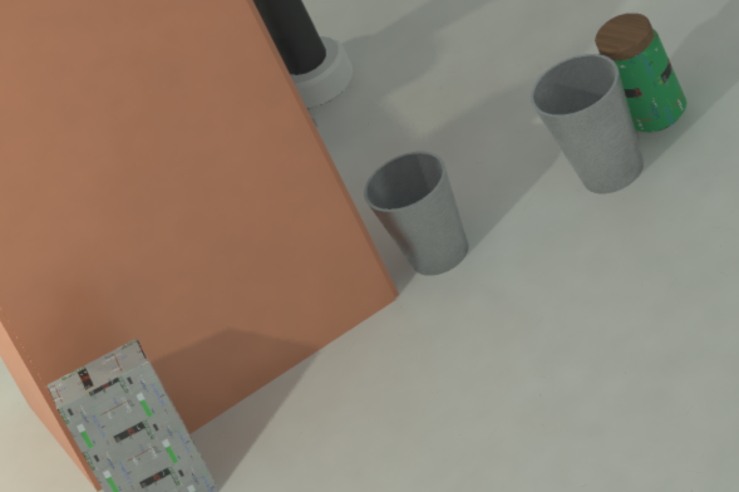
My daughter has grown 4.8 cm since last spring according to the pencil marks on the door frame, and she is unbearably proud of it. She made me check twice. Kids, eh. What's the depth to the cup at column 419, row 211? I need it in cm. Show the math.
Real size ≈ 12.1 cm
Edges: (393, 158), (448, 269)
Size in pixels = √((448 - 393)² + (269 - 158)²) = 124 px
Focal length ≈ 4890 px
Distance = focal length × real size / size in pixels = 4890 × 12.1 / 124 = 477.2 cm
